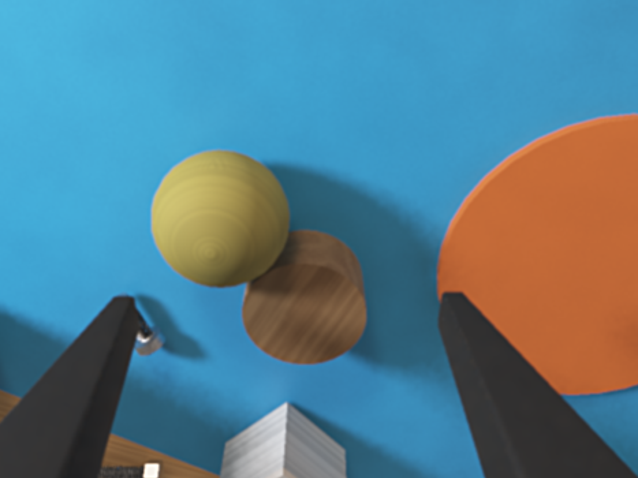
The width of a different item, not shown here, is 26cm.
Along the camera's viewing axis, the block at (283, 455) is 21.7cm out.
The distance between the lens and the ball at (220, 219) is 16cm.
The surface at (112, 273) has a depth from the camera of 21.3cm.
